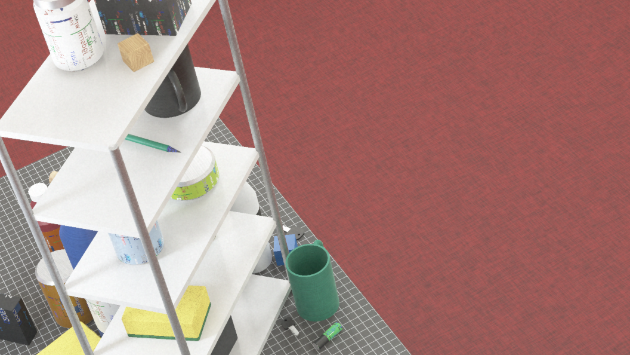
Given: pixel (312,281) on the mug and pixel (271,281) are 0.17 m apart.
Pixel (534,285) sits 3.5 m from the camera.
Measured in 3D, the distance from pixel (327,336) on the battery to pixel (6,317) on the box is 0.61 m.
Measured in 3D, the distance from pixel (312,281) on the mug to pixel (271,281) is 0.17 m.
